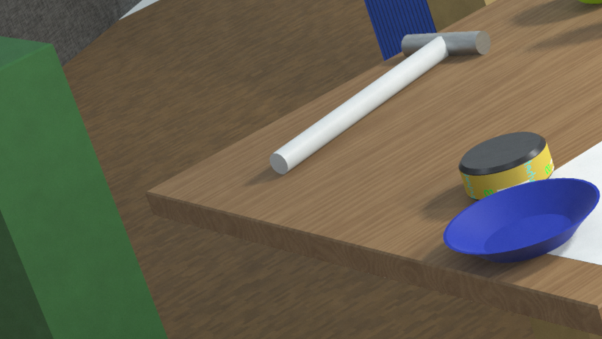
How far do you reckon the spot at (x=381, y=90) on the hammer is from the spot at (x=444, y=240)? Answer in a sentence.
A string stretched from the spot at (x=381, y=90) on the hammer to the spot at (x=444, y=240) would measure 0.48 m.
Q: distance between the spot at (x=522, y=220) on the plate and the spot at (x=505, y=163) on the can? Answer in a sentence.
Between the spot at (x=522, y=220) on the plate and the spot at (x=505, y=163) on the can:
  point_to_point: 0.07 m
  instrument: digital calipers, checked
Going straight from the spot at (x=522, y=220) on the plate to the spot at (x=505, y=163) on the can covers 0.07 m.
